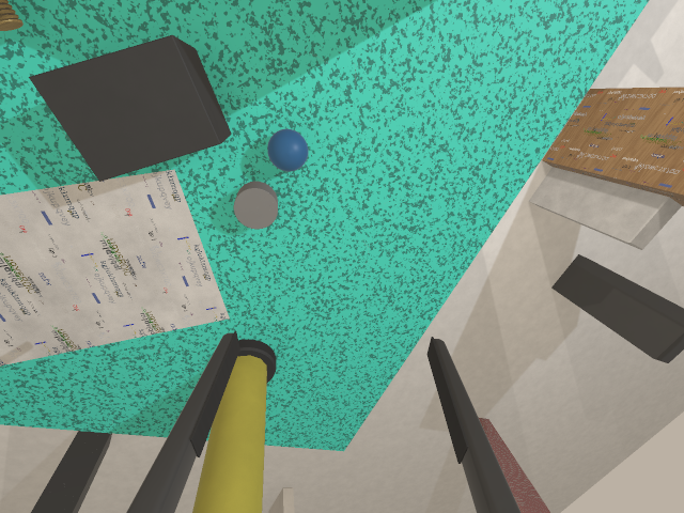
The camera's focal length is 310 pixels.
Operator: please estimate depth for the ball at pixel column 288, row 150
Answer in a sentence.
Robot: The distance from the camera to the ball at pixel column 288, row 150 is 30.6cm.
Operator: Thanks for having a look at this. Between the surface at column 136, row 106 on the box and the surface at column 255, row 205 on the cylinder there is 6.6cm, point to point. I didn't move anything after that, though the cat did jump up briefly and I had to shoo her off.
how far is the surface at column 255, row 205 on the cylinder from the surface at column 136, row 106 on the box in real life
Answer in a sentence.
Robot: A straight line from the surface at column 136, row 106 on the box to the surface at column 255, row 205 on the cylinder would be 6.6cm long.
